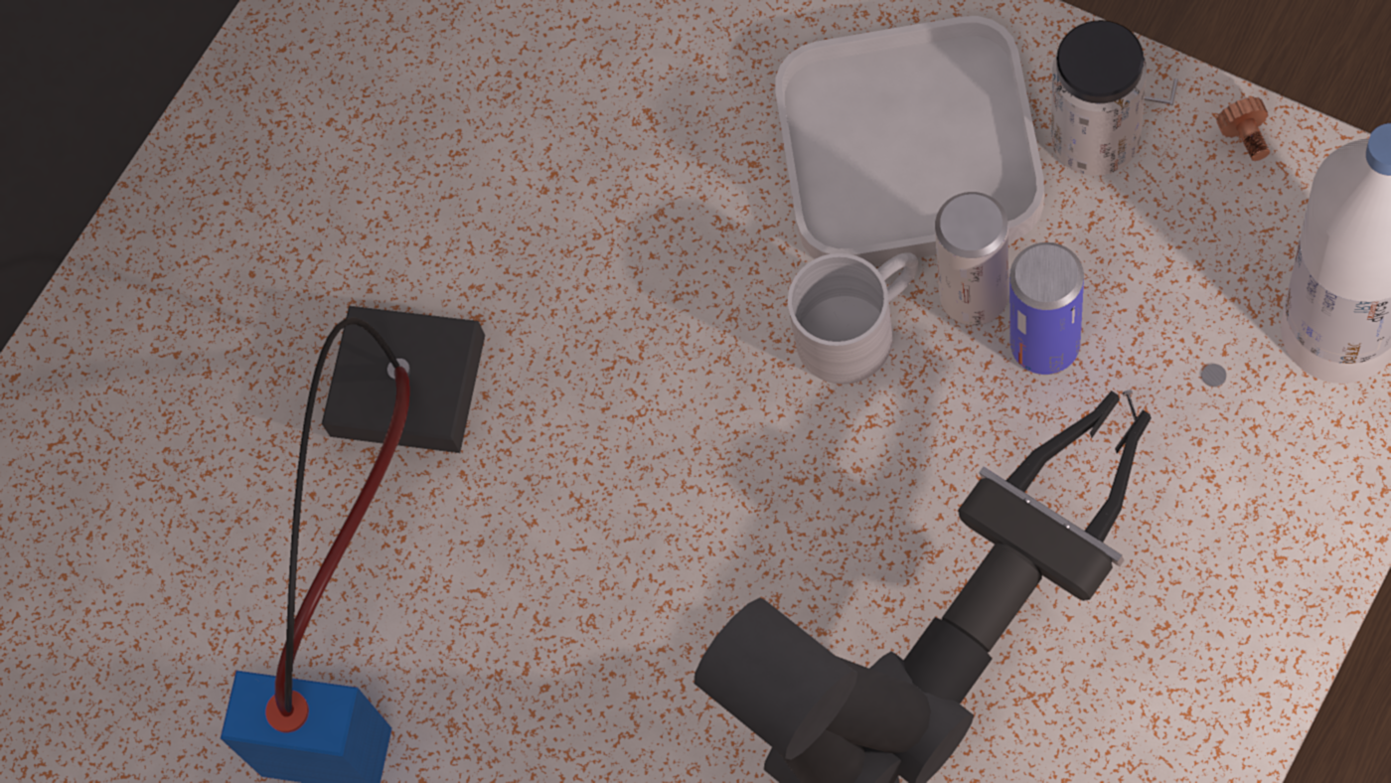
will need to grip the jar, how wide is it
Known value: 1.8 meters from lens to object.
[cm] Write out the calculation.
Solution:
Distance from the camera: about 180.0 cm (from the question)
Edges: (1051, 96), (1143, 99)
Size in pixels = sqrt((1143 - 1051)^2 + (99 - 96)^2) = 92 px
Focal length: about 2740 px
Real size = distance from the camera * size in pixels / focal length = 180.0 * 92 / 2740 = 6.0 cm
